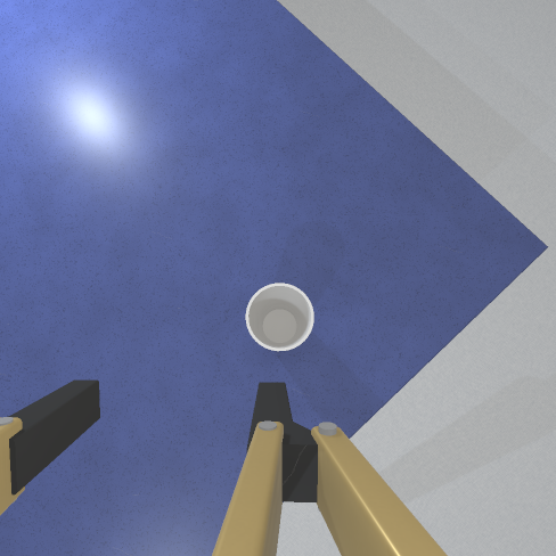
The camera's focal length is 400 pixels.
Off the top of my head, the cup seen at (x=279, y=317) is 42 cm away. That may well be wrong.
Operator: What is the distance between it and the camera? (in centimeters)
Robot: Around 51.5 cm
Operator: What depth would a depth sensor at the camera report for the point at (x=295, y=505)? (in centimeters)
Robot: Around 112.6 cm
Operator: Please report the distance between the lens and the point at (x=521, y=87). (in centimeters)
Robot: Around 140.1 cm
